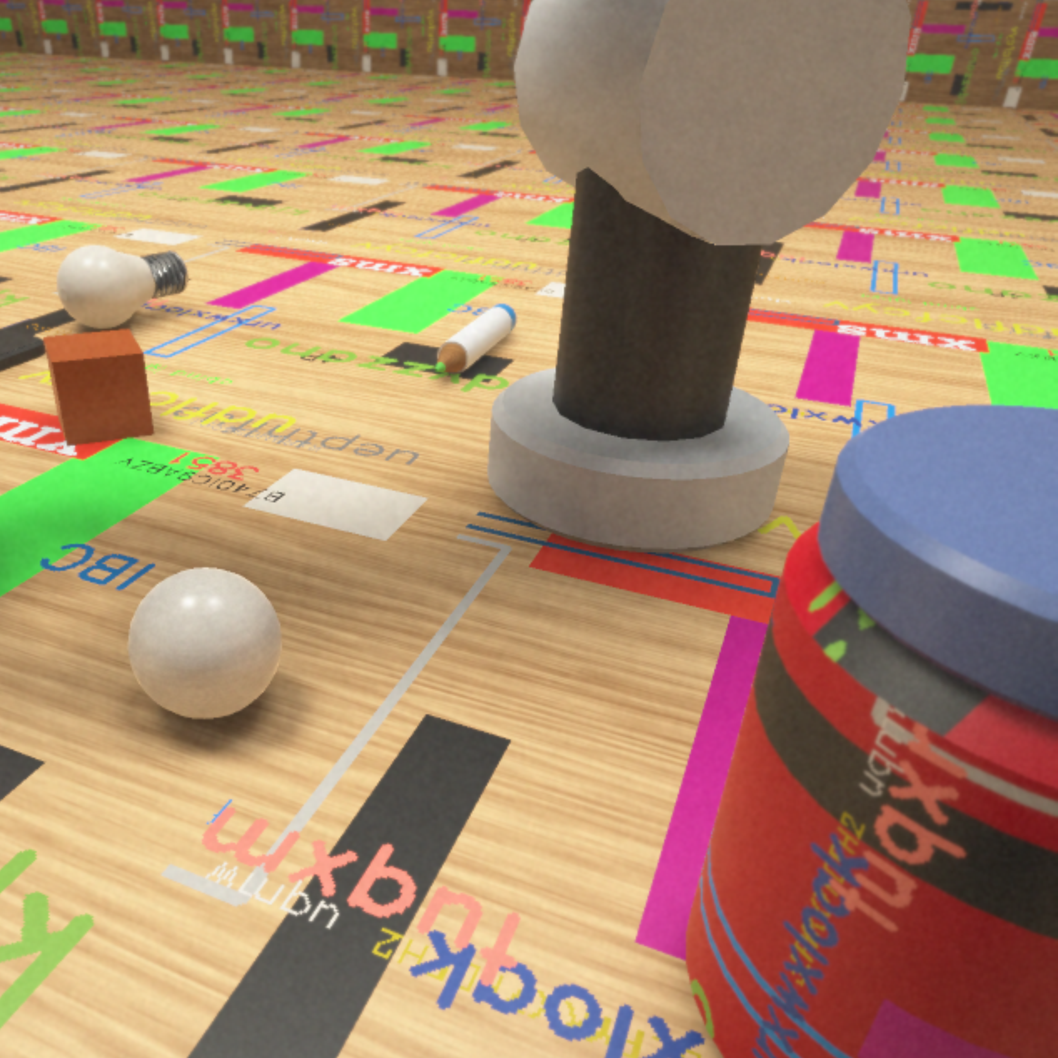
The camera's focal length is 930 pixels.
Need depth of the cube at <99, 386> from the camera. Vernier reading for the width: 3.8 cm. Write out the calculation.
Real size = 3.8 cm (given)
Opposite edges: (54, 392), (146, 379)
Size in the image = sqrt((146 - 54)**2 + (392 - 379)**2) = 93 px
Depth = focal length * real size / size in the image = 930 * 3.8 / 93 = 38.0 cm
